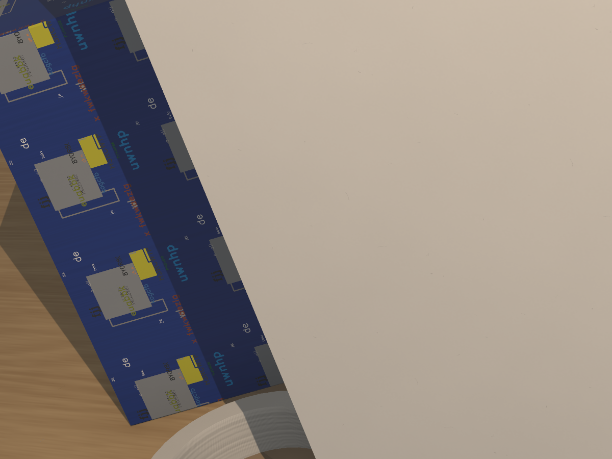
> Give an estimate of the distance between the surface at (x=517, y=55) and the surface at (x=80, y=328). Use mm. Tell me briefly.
Approximately 507 mm.
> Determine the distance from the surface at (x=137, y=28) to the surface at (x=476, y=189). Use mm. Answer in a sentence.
It comes to 120 mm.
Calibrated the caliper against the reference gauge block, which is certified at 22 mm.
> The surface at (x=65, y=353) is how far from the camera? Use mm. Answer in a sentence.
That's 962 mm.
